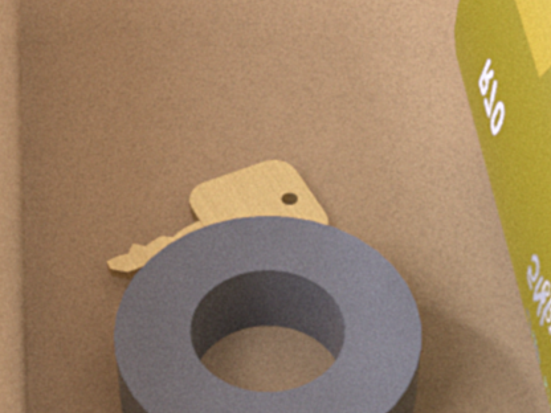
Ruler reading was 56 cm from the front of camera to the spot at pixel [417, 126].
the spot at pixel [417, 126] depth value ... 56 cm.
